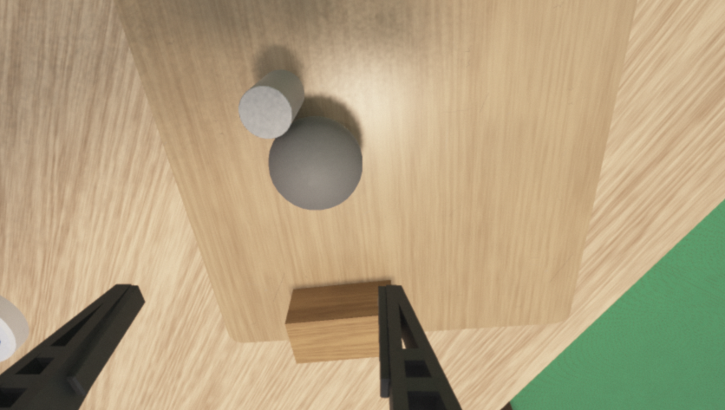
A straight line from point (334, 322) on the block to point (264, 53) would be 22 centimeters long.
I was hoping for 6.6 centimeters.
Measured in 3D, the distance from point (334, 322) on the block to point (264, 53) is 22 centimeters.
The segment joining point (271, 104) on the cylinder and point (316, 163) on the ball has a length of 4.4 centimeters.
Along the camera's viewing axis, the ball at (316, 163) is 24.7 centimeters out.
